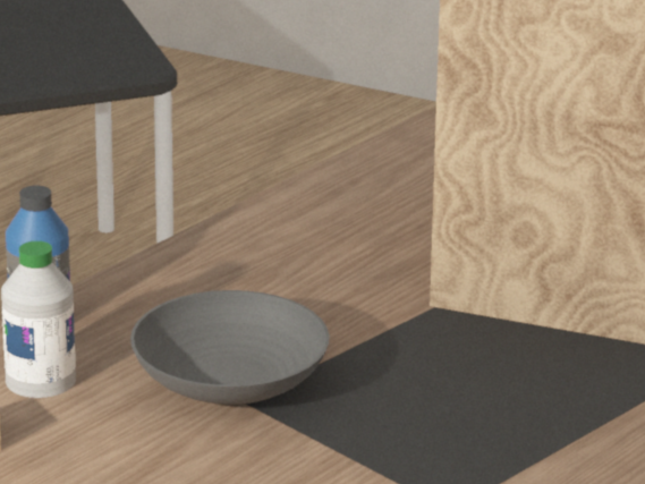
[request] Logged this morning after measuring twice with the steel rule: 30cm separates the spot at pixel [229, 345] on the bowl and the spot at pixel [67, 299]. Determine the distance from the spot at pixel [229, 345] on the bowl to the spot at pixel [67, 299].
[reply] I get 30cm.
